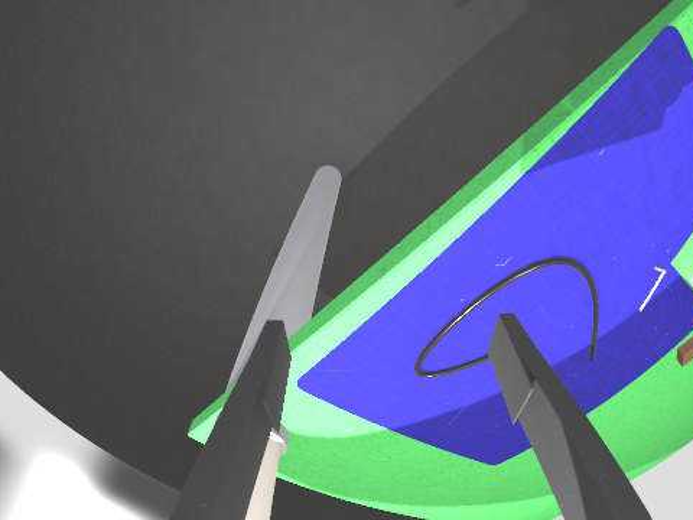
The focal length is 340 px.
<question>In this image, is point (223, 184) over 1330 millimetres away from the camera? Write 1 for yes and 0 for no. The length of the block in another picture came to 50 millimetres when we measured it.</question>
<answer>0.</answer>
